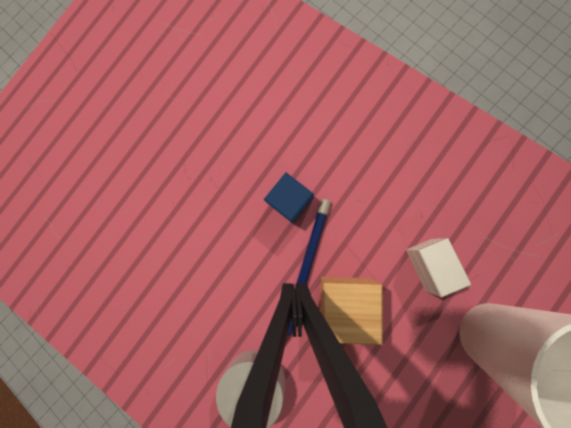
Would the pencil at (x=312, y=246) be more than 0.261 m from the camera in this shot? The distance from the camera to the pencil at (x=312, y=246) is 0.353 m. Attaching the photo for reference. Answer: yep
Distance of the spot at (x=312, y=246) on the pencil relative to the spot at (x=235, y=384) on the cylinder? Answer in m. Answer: Straight line: 0.181 m.
